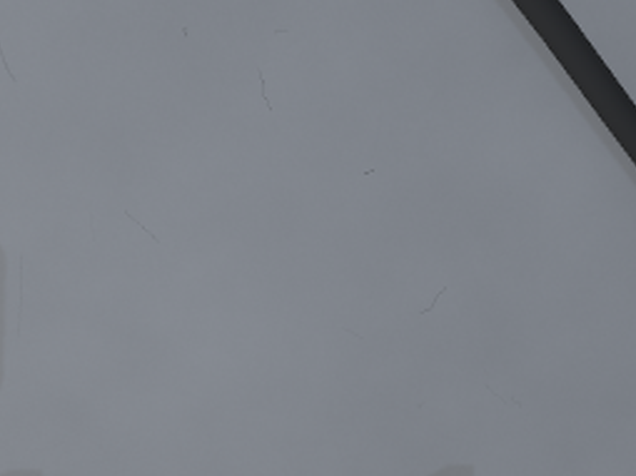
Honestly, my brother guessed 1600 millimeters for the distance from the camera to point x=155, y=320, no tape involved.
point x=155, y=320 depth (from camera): 207 millimeters.
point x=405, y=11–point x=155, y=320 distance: 82 millimeters.
